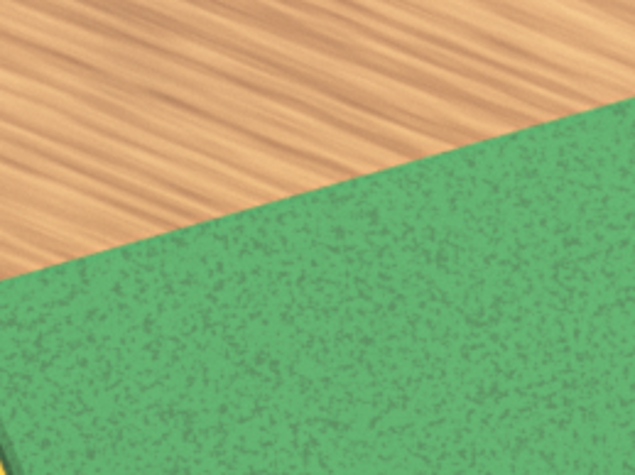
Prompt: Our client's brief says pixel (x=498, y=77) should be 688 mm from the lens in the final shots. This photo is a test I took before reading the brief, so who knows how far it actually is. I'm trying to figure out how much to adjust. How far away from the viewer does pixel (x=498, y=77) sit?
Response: approximately 483 mm

